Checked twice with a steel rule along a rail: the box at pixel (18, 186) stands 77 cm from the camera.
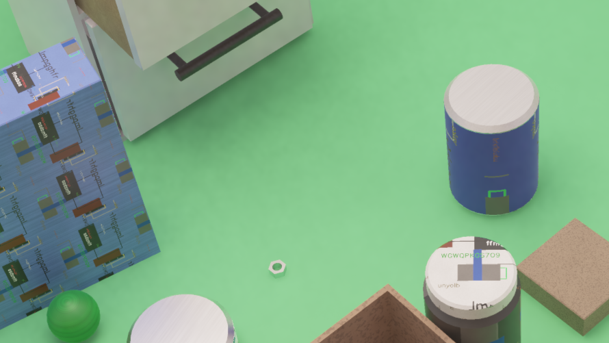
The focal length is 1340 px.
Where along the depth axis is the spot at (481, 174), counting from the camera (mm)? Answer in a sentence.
The depth of the spot at (481, 174) is 821 mm.
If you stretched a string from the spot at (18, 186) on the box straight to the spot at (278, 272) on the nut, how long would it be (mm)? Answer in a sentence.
The segment joining the spot at (18, 186) on the box and the spot at (278, 272) on the nut has a length of 173 mm.
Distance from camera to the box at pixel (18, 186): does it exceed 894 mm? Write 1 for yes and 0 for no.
0
